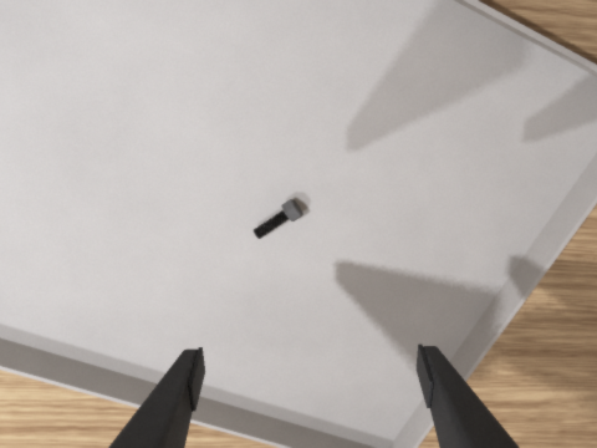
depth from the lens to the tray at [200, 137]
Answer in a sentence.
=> The z-distance from the camera to the tray at [200, 137] is 9.6 inches.
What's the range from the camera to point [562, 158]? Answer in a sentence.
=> In camera coordinates, point [562, 158] has a depth of 10.1 inches.
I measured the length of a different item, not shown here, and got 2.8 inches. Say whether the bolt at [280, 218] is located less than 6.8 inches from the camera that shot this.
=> no
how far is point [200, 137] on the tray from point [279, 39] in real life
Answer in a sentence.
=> Taking depth into account, point [200, 137] on the tray and point [279, 39] are 2.2 inches apart.
